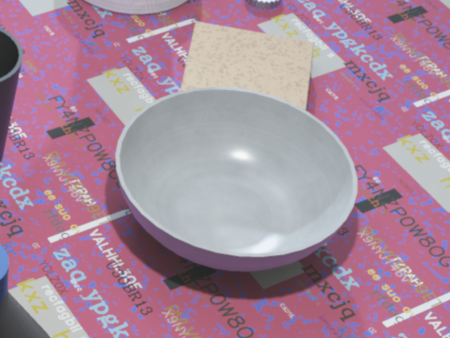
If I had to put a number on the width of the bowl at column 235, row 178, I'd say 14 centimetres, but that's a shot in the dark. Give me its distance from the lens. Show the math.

Physical size: about 17.7 cm
Endpoints: (115, 161), (355, 198)
Size in the image = sqrt((355 - 115)^2 + (198 - 161)^2) = 243 px
Focal length: about 1330 px
Depth = focal length * physical size / size in the image = 1330 * 17.7 / 243 = 96.9 cm
